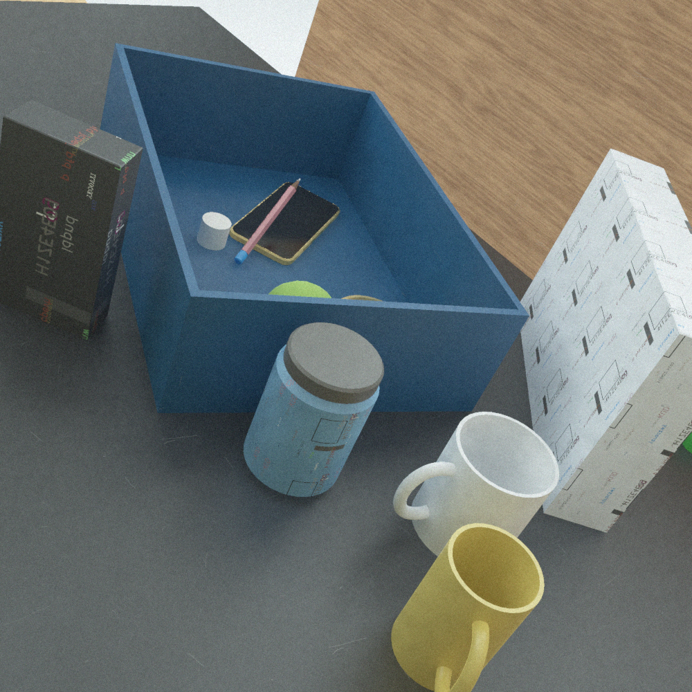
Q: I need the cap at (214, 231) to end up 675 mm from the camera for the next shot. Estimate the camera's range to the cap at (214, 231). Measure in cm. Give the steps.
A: Physical size ≈ 2.8 cm
Edges: (200, 227), (228, 235)
Size in pixels = √((228 - 200)² + (235 - 227)²) = 29 px
Focal length ≈ 850 px
Distance from the camera = focal length · physical size / size in pixels = 850 · 2.8 / 29 = 82.1 cm
